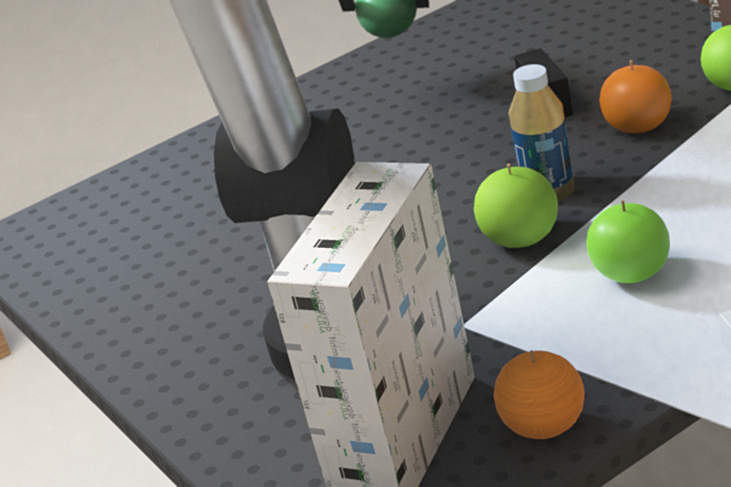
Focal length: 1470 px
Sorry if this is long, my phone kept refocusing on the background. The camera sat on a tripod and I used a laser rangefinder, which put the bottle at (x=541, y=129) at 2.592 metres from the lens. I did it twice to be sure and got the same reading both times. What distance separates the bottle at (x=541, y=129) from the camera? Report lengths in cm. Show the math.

Distance from the camera ≈ 259.2 cm, as given
So the depth is 259.2 cm.
